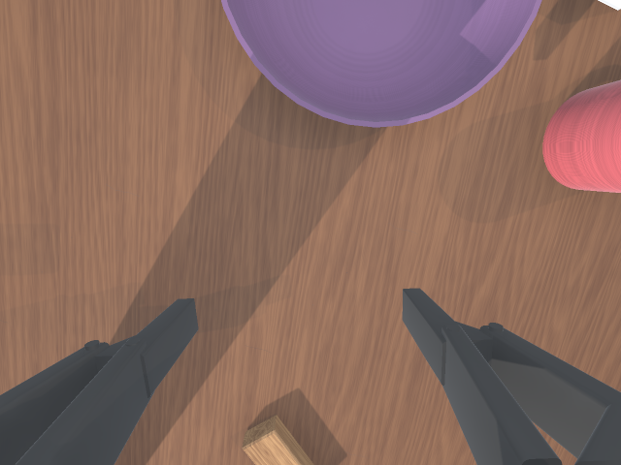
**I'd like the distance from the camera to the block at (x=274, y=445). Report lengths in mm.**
253 mm

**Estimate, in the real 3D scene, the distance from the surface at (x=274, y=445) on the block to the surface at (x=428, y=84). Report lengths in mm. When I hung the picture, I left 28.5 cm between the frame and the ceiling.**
299 mm

